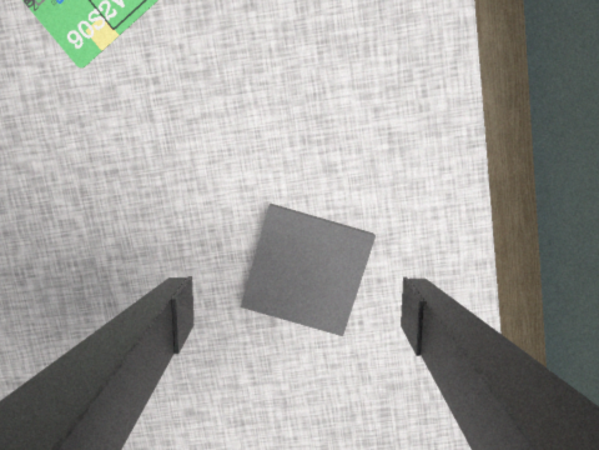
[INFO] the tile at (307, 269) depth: 0.26 meters.
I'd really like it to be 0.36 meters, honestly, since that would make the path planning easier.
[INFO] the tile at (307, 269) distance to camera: 0.26 meters.
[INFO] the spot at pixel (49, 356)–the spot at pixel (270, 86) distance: 0.21 meters.
